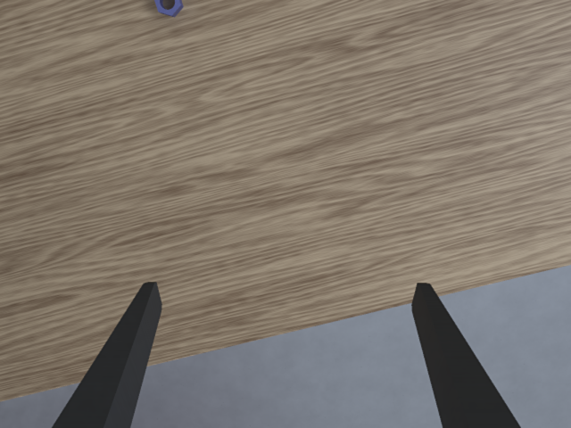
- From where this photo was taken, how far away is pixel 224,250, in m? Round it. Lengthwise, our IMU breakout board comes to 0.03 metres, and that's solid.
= 0.36
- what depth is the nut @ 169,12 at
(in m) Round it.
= 0.3
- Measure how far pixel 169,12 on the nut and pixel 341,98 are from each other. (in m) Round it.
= 0.13
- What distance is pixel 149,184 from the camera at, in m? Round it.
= 0.34
